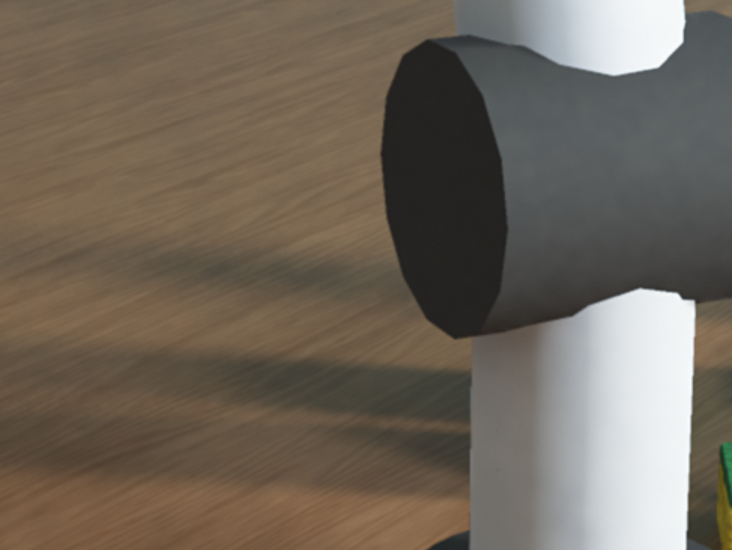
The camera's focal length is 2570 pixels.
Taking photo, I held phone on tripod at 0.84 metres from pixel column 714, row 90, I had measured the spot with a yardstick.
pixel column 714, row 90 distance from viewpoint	0.84 metres
